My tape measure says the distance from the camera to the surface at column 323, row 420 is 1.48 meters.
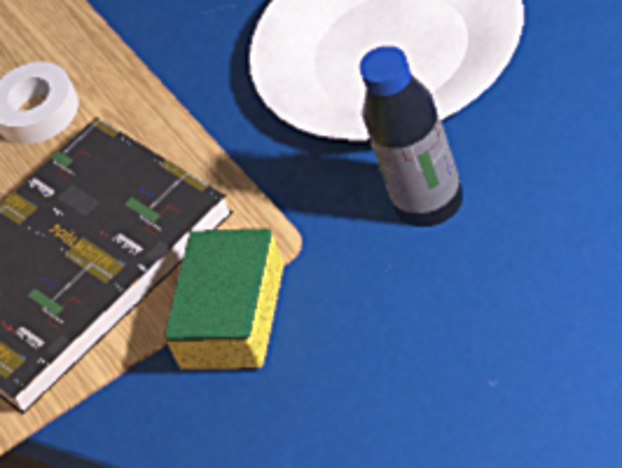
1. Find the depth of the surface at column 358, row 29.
1.68 meters
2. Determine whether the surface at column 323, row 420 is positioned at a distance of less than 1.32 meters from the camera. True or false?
false
